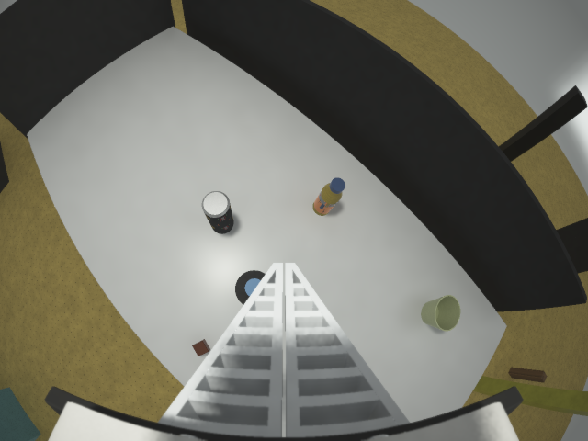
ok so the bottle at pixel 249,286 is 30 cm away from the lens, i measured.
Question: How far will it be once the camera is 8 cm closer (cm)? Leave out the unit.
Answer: 22

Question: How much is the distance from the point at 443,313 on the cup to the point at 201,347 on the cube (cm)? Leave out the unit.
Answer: 45.6

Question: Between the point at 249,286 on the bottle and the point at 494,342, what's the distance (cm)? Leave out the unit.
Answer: 61.3

